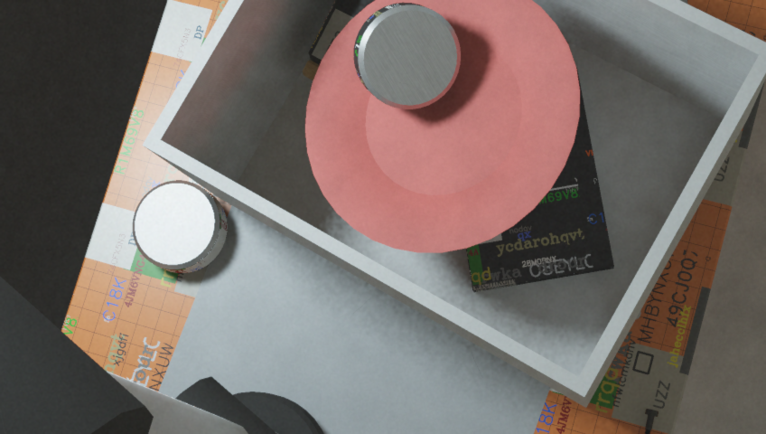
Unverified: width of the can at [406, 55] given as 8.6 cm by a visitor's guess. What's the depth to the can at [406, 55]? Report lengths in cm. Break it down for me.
Physical span ≈ 8.7 cm
Endpoints: (369, 17), (444, 92)
Apparent span = sqrt((444 - 369)^2 + (92 - 17)^2) = 106 px
Focal length ≈ 1350 px
Depth = focal length * physical span / apparent span = 1350 * 8.7 / 106 = 110.8 cm
